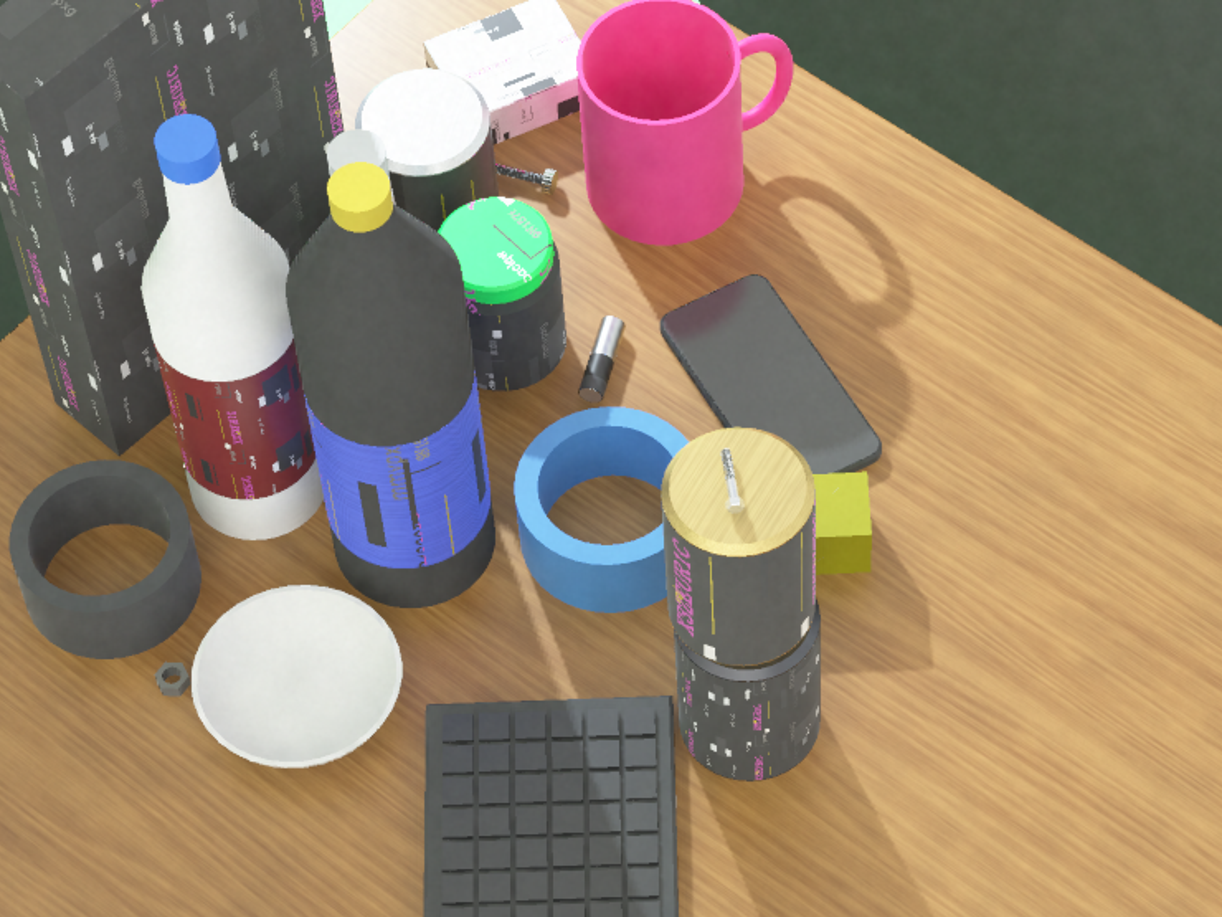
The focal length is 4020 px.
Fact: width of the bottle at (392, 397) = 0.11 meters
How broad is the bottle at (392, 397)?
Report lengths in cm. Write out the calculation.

True span ≈ 11.0 cm (given)
Answer: 11.0 cm
